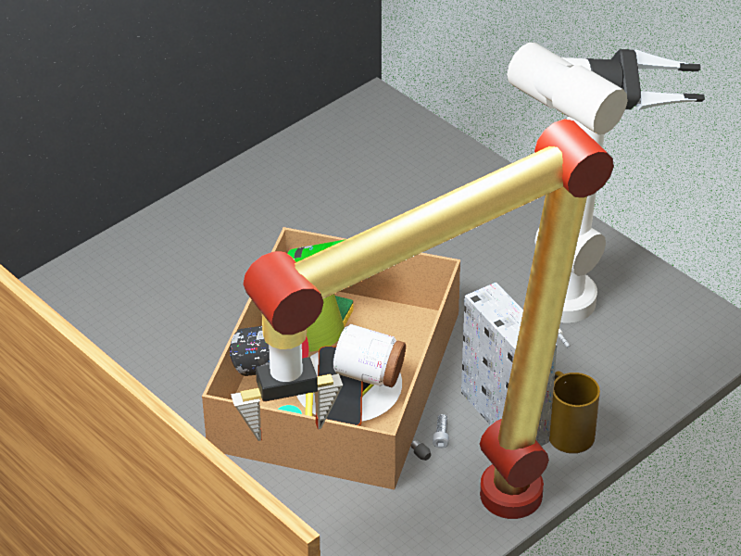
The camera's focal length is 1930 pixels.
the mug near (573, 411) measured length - 12 centimetres
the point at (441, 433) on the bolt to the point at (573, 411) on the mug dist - 21 centimetres
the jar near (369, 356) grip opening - 10 centimetres
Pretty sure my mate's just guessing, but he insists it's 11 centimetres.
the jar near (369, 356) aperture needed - 10 centimetres
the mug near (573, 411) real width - 7 centimetres
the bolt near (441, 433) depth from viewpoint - 297 centimetres
